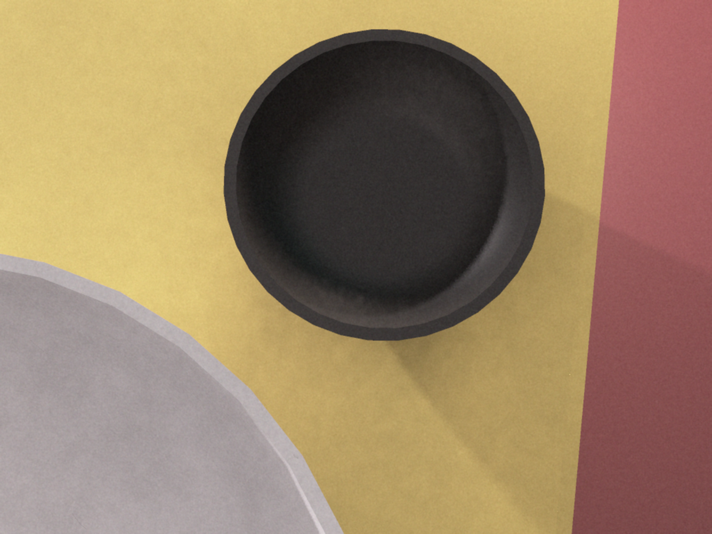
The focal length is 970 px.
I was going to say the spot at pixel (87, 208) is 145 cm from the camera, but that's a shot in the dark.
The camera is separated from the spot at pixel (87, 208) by 25 cm.
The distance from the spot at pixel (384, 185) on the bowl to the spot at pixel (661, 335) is 50 cm.
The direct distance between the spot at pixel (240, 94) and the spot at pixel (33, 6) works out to 6 cm.
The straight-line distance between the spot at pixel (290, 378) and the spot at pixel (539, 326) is 7 cm.
